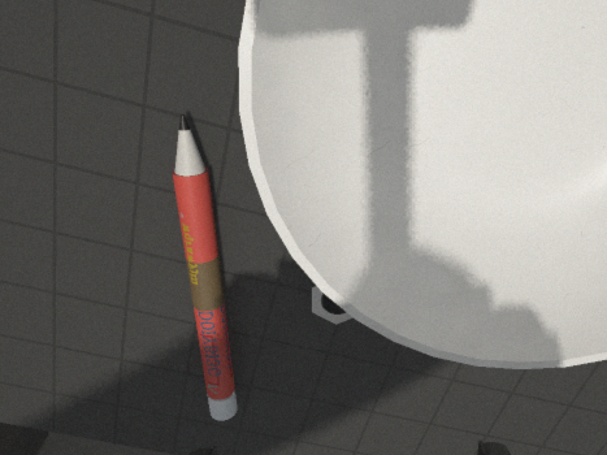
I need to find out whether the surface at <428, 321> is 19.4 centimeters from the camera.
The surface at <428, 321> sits 15.4 centimeters from the camera.
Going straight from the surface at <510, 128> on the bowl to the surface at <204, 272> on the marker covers 11.7 centimeters.
